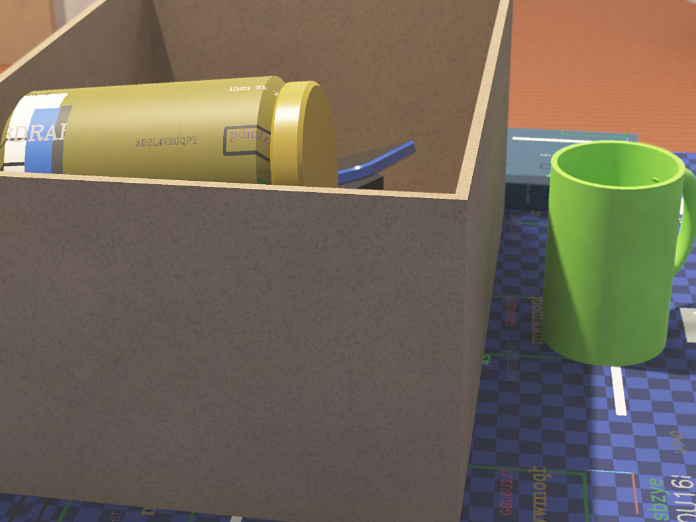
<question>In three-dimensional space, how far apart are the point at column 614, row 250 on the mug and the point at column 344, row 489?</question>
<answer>The direct distance between the point at column 614, row 250 on the mug and the point at column 344, row 489 works out to 213 mm.</answer>
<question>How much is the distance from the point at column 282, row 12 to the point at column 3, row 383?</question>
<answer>The 3D distance between the point at column 282, row 12 and the point at column 3, row 383 comes to 387 mm.</answer>
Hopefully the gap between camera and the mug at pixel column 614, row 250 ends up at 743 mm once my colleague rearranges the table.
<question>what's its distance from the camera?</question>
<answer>The mug at pixel column 614, row 250 has a depth from the camera of 699 mm.</answer>
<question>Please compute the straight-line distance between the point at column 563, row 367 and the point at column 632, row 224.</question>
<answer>A straight line from the point at column 563, row 367 to the point at column 632, row 224 would be 94 mm long.</answer>
